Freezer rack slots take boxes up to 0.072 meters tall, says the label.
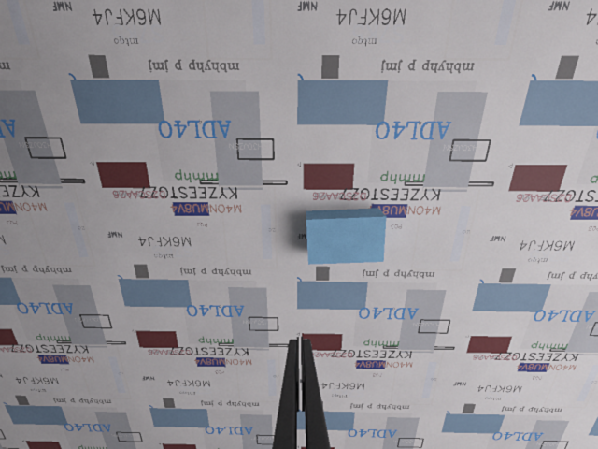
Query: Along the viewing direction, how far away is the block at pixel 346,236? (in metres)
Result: That's 0.204 meters.
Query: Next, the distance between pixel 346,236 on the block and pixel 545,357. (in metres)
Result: Close to 0.237 meters.
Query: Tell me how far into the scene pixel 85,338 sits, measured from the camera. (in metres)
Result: The camera is 0.266 meters from pixel 85,338.
